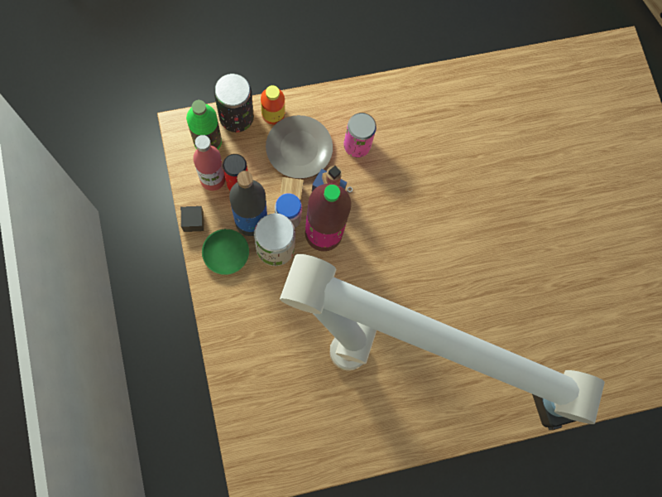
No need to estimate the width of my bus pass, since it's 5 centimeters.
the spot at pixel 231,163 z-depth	164 centimeters
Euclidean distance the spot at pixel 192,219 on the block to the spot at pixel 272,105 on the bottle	32 centimeters
